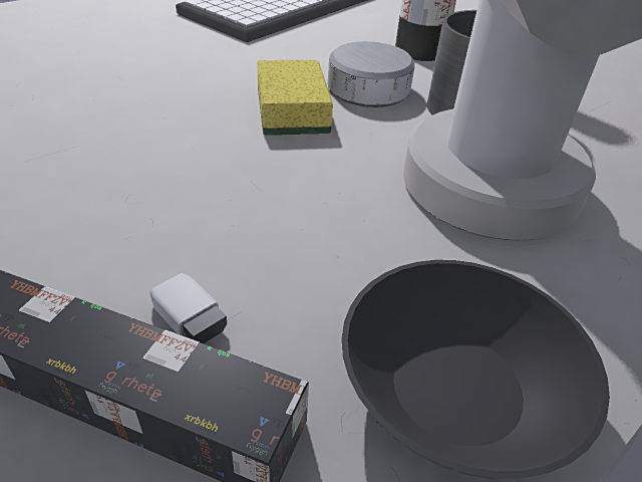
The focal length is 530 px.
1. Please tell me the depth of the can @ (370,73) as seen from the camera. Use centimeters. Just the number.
49.3
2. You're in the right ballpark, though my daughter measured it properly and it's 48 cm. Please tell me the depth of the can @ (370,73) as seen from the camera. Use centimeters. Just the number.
48
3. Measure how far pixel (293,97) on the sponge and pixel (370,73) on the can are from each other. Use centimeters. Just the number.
8.3
